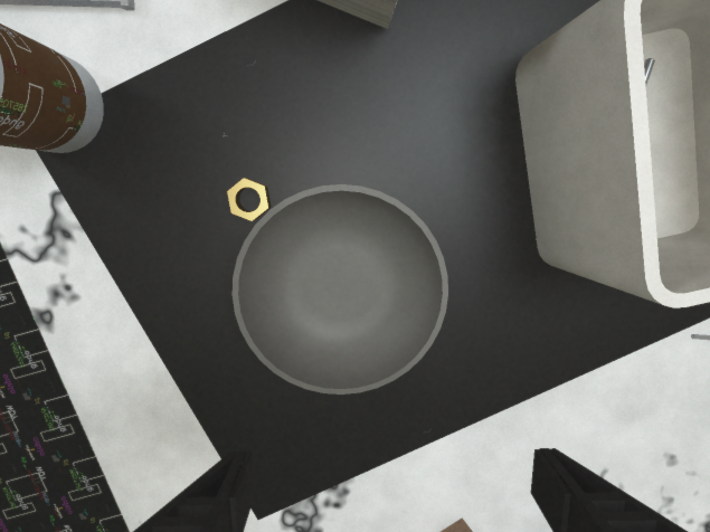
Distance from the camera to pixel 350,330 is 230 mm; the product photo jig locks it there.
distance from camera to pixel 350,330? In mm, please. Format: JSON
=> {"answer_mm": 230}
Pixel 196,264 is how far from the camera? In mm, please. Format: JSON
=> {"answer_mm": 224}
